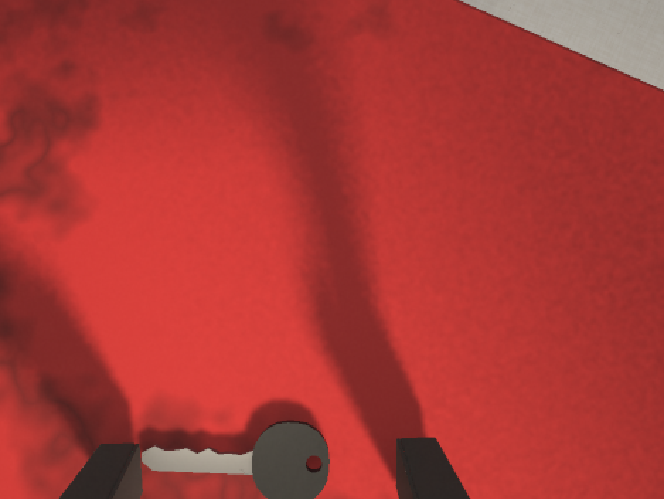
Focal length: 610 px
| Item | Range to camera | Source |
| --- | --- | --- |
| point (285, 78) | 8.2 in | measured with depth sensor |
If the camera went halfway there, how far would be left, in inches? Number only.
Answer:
4.1
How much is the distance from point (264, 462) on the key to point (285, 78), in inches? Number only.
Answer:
4.9
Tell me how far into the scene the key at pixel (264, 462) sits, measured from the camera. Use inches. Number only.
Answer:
7.5
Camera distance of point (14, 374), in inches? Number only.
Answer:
7.7
